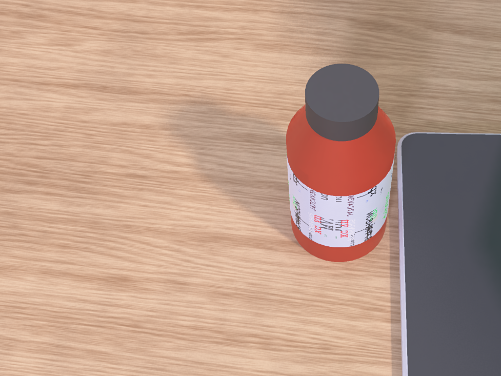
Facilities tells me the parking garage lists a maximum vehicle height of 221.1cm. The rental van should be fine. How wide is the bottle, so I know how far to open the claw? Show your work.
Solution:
Depth ≈ 38.4 cm
Endpoints: (287, 162), (393, 162)
Size in the image = 393 - 287 = 106 px
Focal length ≈ 890 px
True size = depth * size in the image / focal length = 38.4 * 106 / 890 = 4.6 cm
